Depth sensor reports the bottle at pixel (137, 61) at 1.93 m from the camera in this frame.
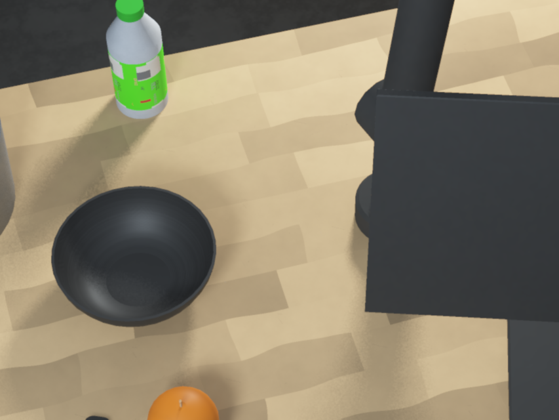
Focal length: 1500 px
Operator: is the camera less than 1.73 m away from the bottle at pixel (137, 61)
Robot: No
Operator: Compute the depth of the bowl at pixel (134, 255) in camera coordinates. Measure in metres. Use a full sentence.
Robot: In camera coordinates, the bowl at pixel (134, 255) has a depth of 1.88 m.
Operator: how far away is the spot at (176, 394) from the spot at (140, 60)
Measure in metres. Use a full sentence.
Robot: In the real scene, the spot at (140, 60) and the spot at (176, 394) are separated by 0.47 m, point to point.
